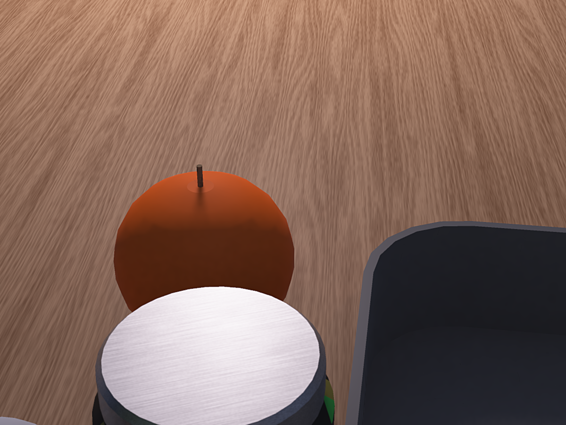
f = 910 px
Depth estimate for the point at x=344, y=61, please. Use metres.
approximately 0.72 m
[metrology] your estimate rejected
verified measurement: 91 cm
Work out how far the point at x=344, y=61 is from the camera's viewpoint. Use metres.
0.91 m
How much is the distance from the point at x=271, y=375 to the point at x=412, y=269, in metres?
approximately 0.206 m
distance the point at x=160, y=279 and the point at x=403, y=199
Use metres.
approximately 0.254 m
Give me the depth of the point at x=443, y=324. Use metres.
approximately 0.548 m
